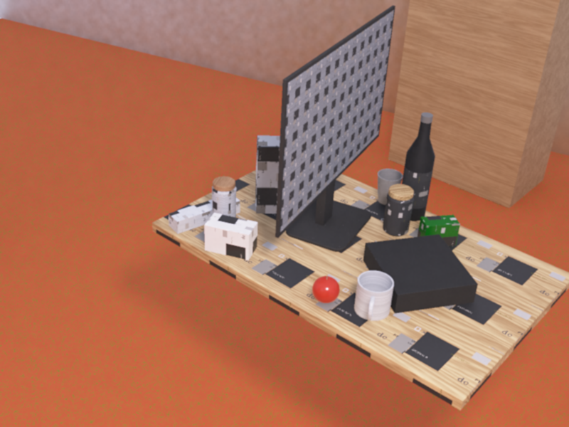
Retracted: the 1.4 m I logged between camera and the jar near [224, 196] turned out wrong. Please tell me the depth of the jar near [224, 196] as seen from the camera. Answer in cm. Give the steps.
True span ≈ 9.7 cm
Endpoints: (224, 176), (224, 214)
Apparent span = 214 − 176 = 38 px
Focal length ≈ 740 px
Distance from the camera = focal length × true span ÷ apparent span = 740 × 9.7 ÷ 38 = 188.9 cm
